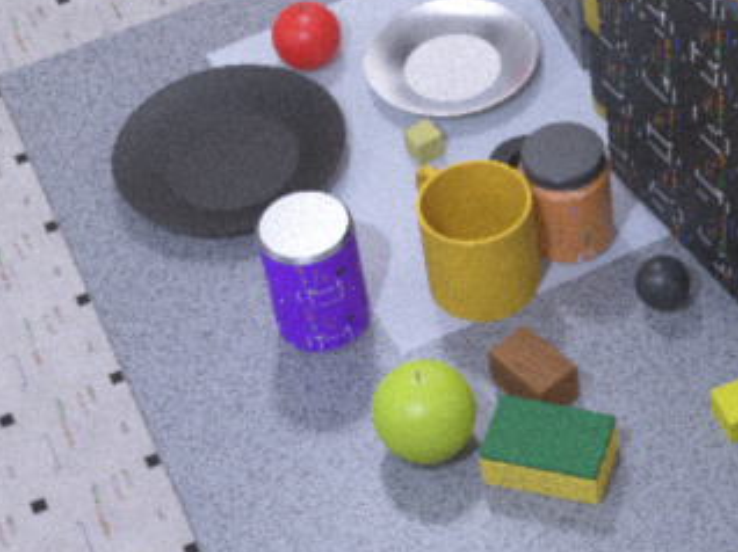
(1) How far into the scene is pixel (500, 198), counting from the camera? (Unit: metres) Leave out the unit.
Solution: 1.81
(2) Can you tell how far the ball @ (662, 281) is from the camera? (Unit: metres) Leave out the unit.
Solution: 1.75
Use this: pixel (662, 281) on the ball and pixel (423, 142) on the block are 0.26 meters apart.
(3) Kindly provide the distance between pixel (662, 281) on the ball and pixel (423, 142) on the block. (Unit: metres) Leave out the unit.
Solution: 0.26
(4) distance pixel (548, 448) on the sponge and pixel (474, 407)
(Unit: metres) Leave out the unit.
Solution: 0.07
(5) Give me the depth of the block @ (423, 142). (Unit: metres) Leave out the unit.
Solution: 1.91
